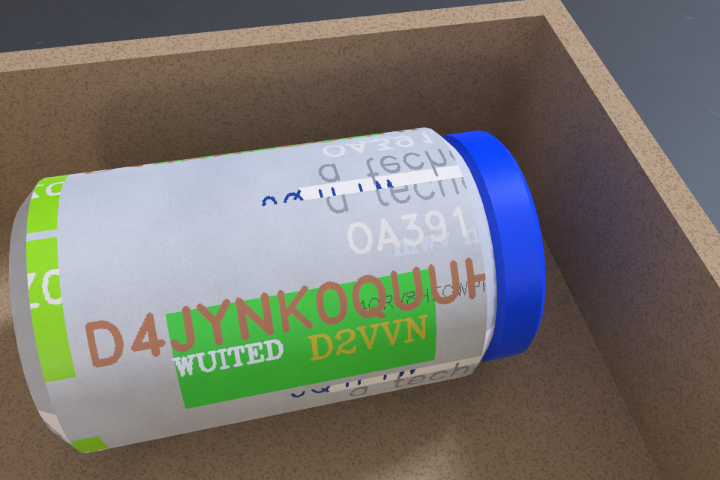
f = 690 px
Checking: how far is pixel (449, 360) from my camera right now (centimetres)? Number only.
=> 19.7
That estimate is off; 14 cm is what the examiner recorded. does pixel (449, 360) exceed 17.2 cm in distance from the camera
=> no
